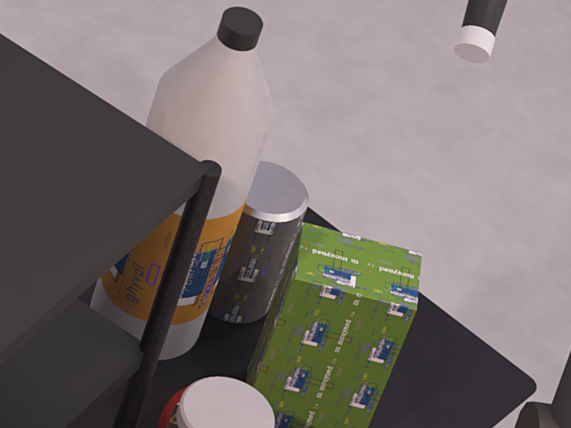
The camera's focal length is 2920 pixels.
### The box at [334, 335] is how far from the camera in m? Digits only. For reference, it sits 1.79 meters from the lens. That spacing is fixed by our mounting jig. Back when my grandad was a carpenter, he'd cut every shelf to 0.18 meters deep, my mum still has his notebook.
1.79

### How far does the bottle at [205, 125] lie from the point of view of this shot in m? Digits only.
1.74

